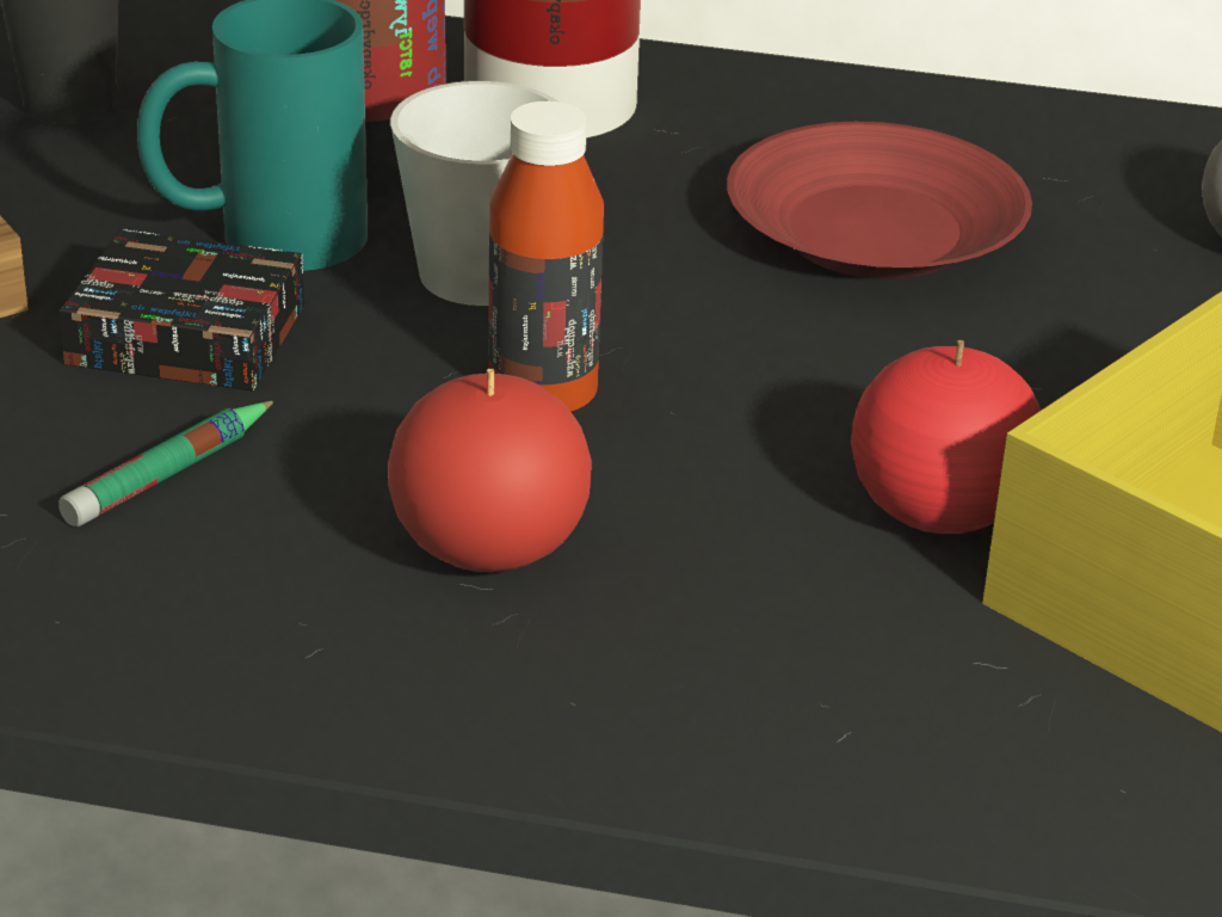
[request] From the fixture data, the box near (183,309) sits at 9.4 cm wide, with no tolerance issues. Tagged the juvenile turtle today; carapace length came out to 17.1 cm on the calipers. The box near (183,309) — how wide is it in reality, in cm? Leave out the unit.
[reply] 9.4
